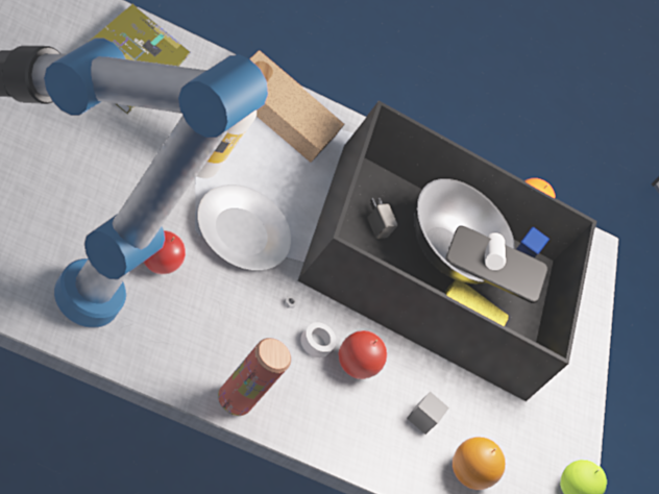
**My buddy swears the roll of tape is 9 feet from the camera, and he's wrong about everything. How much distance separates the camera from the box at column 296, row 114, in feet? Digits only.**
9

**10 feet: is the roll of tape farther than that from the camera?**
no

